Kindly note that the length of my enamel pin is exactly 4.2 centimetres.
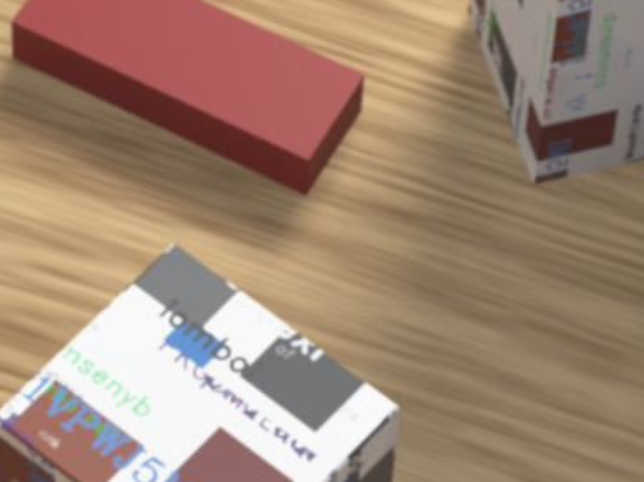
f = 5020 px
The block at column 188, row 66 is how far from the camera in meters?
I'd estimate 1.45 m.
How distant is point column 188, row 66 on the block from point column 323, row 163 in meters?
That's roughly 0.05 m.
